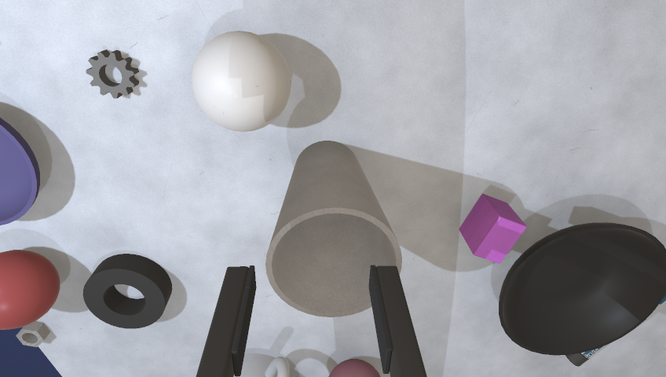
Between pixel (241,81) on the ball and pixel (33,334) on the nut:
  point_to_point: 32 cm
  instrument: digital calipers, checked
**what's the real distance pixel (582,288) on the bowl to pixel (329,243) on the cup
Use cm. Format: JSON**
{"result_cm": 25.9}

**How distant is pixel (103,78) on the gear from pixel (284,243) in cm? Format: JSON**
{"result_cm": 16.4}

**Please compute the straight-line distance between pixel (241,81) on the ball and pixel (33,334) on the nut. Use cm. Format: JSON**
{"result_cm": 32}

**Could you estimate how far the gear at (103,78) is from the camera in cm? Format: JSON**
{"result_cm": 27.4}

